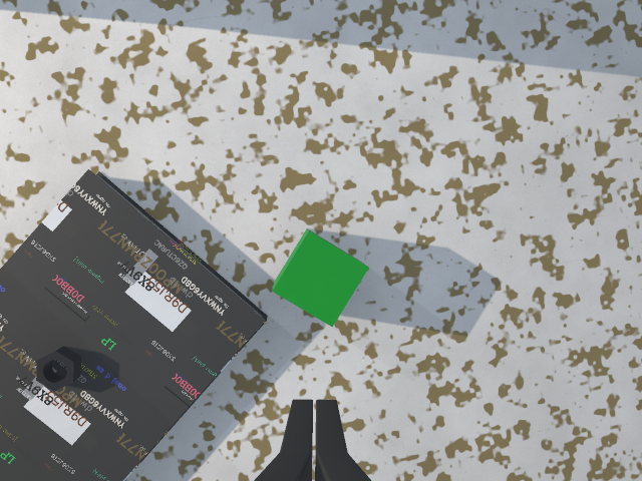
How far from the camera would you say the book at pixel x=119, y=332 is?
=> 28.3 cm
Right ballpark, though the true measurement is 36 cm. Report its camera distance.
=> 36 cm
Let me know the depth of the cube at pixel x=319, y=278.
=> 34 cm
